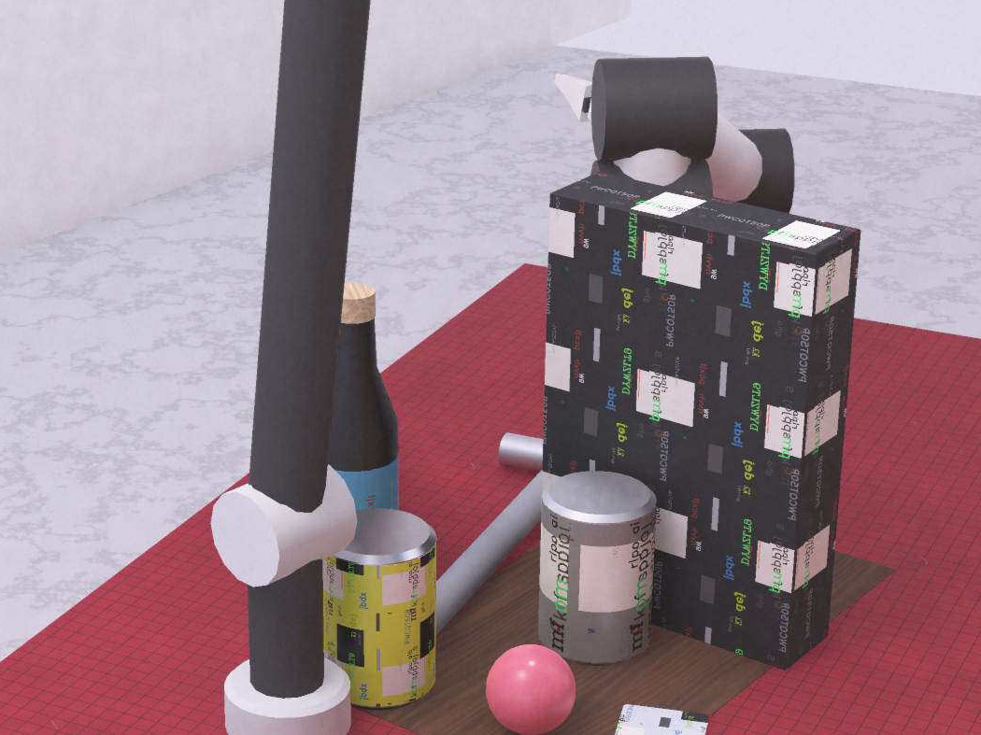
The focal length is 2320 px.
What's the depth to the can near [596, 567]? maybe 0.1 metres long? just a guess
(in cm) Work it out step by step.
True size: about 12.7 cm
Opposite edges: (591, 665), (600, 471)
Size in pixels = sqrt((600 - 591)^2 + (665 - 471)^2) = 194 px
Depth = focal length * true size / size in pixels = 2320 * 12.7 / 194 = 151.9 cm
